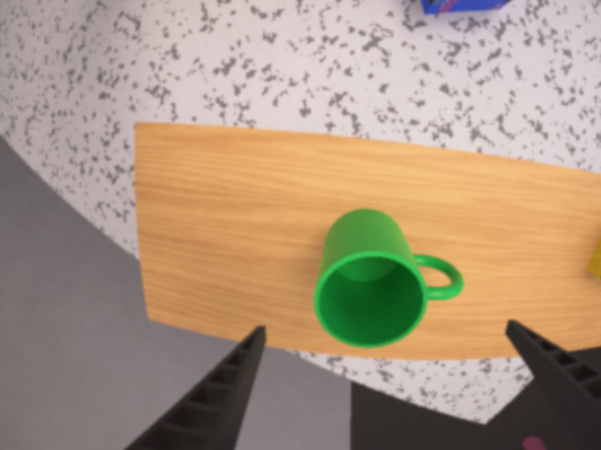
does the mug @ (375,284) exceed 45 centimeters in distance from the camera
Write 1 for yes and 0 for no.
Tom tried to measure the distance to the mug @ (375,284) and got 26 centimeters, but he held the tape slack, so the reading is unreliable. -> 0
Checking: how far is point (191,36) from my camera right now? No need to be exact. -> ~25 centimeters
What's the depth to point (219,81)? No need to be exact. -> ~26 centimeters
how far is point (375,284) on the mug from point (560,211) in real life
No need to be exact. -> ~19 centimeters
